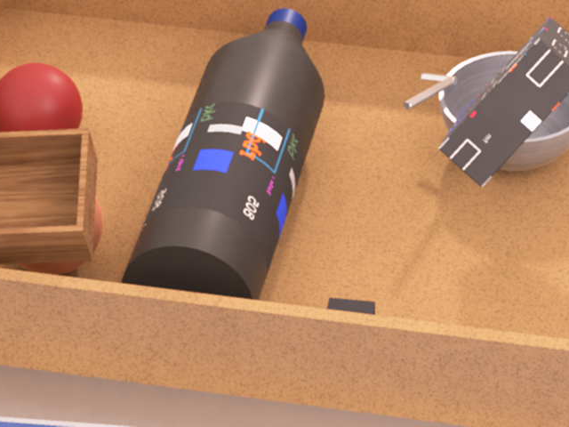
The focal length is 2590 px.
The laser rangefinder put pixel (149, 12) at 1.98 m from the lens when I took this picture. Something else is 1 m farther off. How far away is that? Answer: 2.98 m
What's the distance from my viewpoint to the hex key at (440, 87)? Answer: 1.82 m
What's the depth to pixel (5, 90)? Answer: 1.82 m
